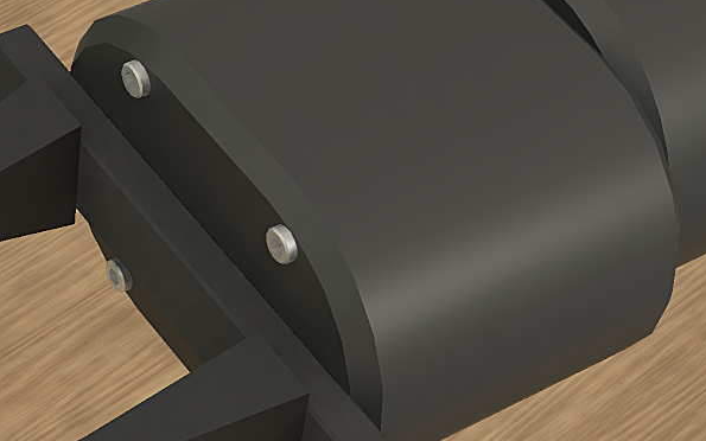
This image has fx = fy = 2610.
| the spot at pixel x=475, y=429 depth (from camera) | 2.002 meters |
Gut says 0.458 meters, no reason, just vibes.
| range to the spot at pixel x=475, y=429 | 2.002 meters |
